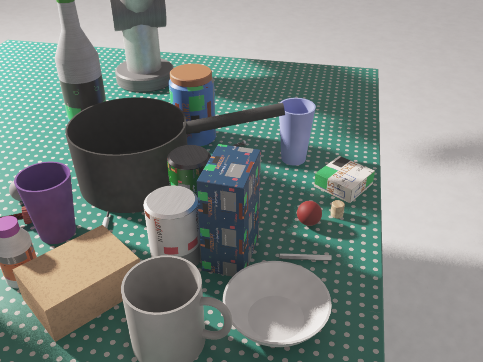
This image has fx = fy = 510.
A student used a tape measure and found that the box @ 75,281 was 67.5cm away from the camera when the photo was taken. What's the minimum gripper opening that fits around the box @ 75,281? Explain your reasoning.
Distance from the camera = 67.5 cm, as given
Edges: (30, 308), (128, 248)
Size in the image = √((128 - 30)² + (308 - 248)²) = 115 px
Actual size = distance from the camera · size in the image / focal length = 67.5 · 115 / 510 = 15.2 cm
